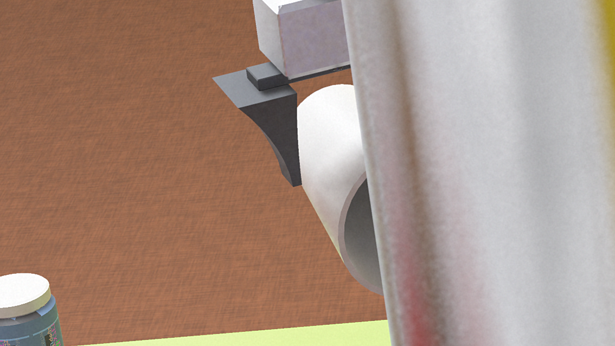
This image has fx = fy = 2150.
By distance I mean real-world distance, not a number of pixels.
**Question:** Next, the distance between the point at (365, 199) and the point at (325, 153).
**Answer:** 6.9 centimetres

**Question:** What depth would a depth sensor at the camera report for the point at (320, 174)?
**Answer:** 101.2 centimetres

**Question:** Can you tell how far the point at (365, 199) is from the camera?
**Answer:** 107.6 centimetres

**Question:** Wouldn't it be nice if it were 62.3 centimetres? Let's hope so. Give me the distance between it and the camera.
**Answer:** 107.6 centimetres

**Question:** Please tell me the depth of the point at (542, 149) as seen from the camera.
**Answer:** 53.7 centimetres

